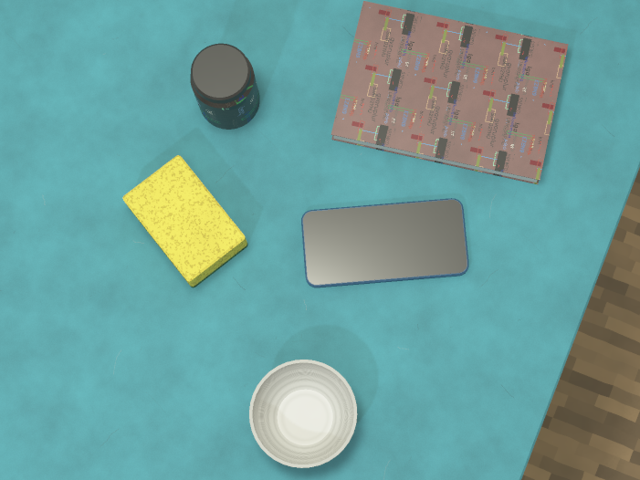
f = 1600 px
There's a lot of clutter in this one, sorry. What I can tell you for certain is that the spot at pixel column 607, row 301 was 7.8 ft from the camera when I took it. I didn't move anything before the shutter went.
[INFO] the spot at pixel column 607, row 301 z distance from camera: 7.8 ft.
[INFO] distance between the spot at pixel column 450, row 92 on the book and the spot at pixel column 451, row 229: 0.5 ft.
